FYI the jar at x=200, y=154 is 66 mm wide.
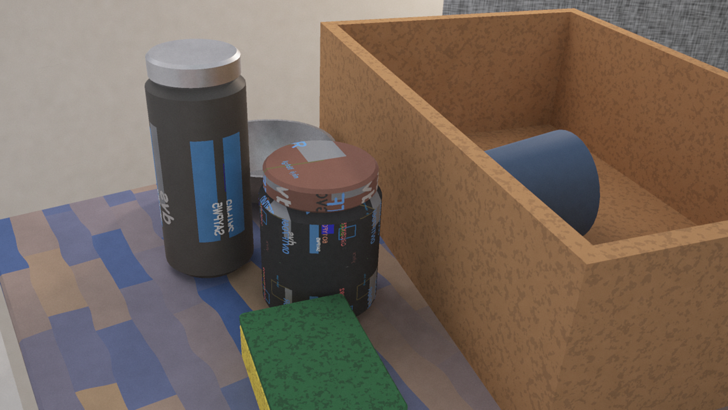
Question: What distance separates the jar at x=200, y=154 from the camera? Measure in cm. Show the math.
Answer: True span = 6.6 cm (your figure)
Edge pixels: (154, 163), (248, 152)
Span in pixels = √((248 − 154)² + (163 − 152)²) = 95 px
Focal length ≈ 680 px
Depth = focal length × true span / span in pixels = 680 × 6.6 / 95 = 47.2 cm
